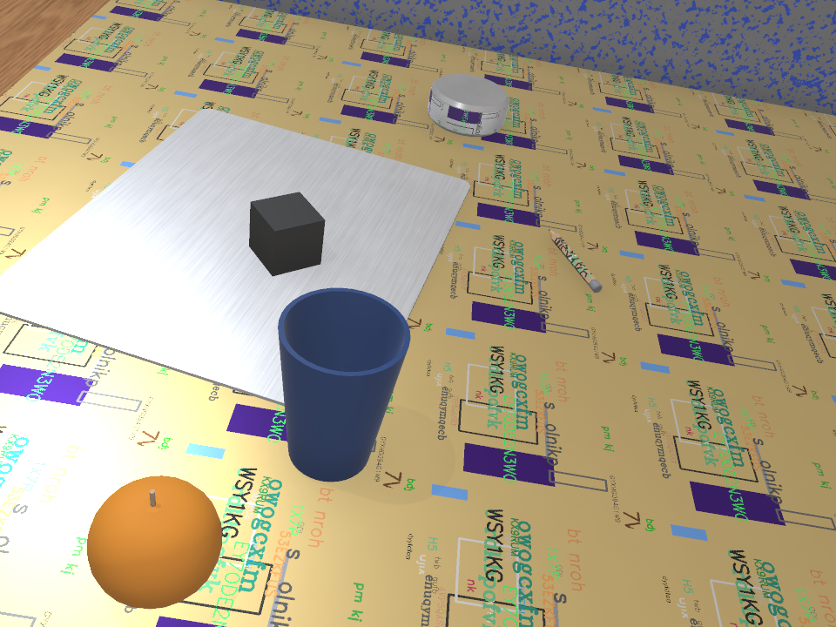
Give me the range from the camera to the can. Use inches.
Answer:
33.2 in
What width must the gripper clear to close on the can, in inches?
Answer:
3.2 in
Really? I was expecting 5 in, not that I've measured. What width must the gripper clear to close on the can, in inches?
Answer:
3.2 in
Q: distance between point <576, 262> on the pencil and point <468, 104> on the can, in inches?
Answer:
9.3 in
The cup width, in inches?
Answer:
2.5 in
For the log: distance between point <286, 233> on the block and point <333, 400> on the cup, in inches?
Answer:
8.4 in
